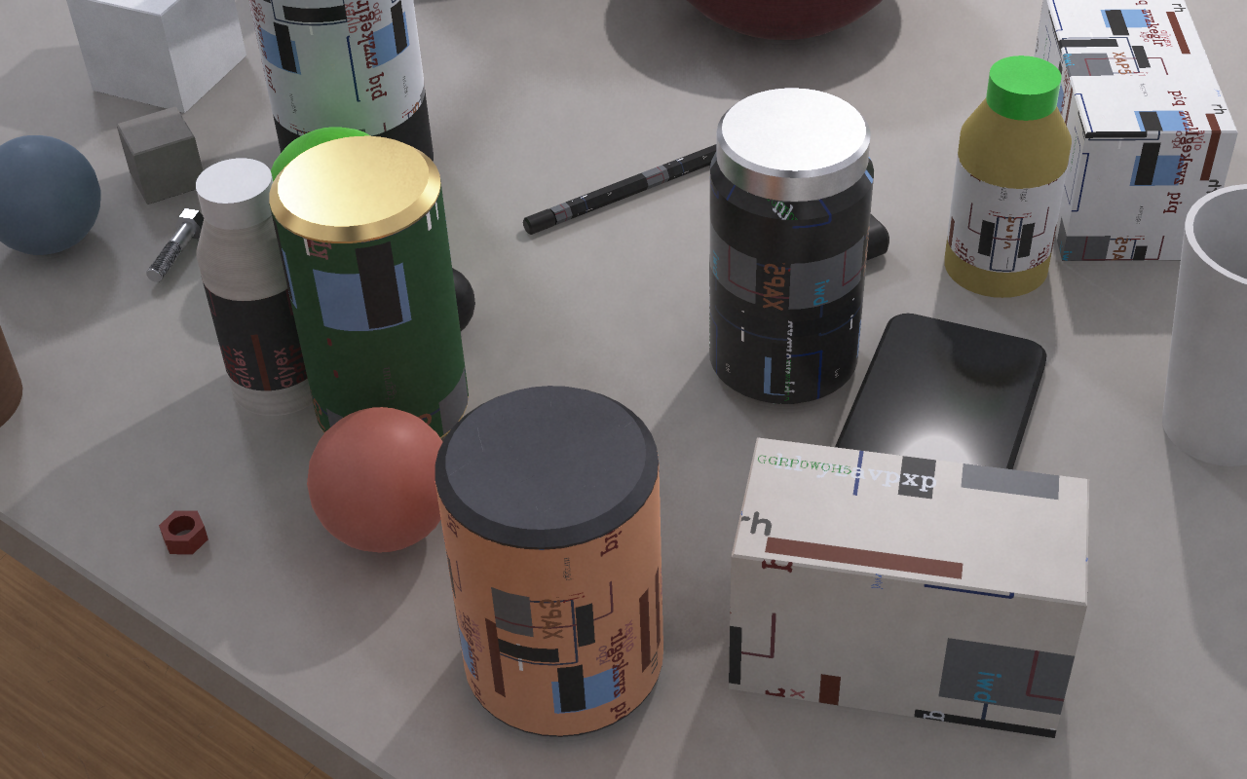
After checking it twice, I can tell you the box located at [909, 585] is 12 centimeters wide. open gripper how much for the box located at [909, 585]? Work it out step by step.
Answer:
Real span = 12.0 cm, as given
So the width is 12.0 cm.
